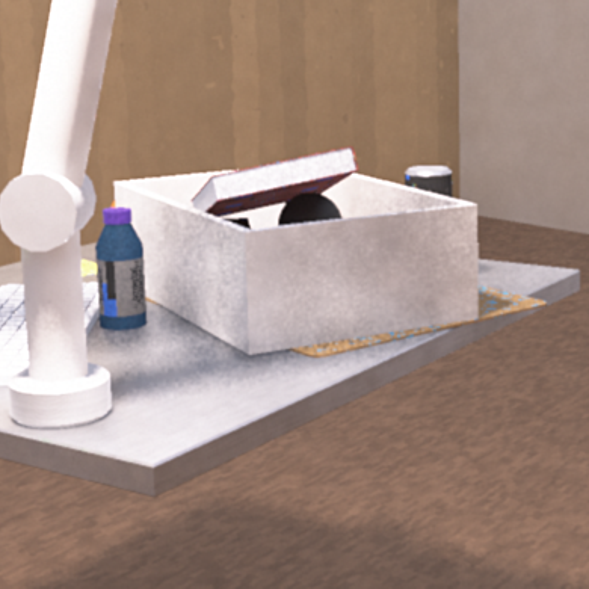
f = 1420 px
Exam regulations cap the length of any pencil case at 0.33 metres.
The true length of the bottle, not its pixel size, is 0.13 metres.
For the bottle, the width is 0.05 metres.
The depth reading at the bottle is 1.46 metres.
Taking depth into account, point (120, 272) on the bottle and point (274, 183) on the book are 0.18 metres apart.
